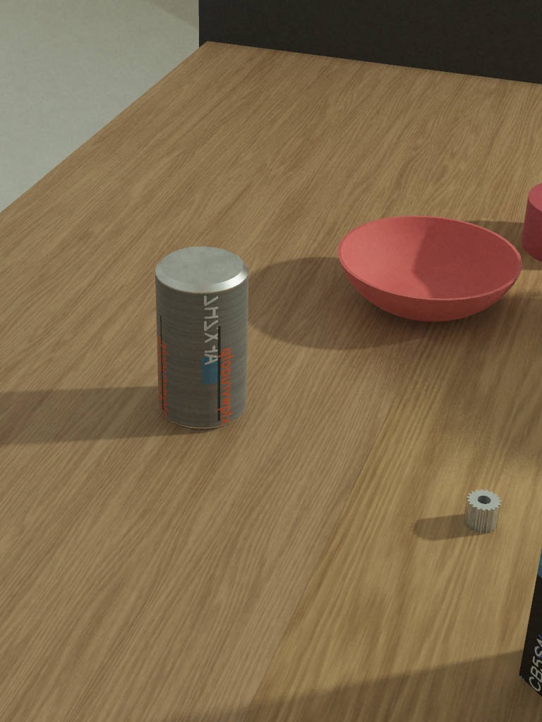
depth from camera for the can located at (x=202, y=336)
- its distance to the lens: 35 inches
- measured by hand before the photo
The camera is 35 inches from the can located at (x=202, y=336).
